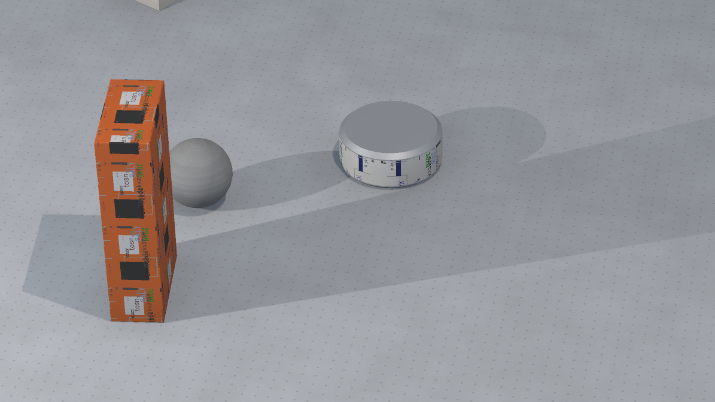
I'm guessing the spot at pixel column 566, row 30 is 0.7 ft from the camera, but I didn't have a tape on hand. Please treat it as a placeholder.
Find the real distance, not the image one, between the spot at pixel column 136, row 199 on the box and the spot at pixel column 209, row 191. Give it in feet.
0.5 ft

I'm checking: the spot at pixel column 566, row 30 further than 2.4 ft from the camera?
Yes

